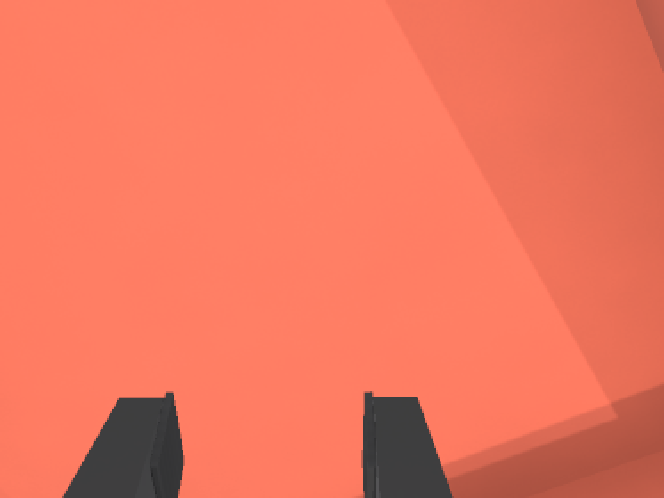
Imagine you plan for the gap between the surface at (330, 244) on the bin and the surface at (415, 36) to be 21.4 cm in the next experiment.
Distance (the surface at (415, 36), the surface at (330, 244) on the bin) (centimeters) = 5.7
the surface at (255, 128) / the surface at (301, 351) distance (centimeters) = 6.9
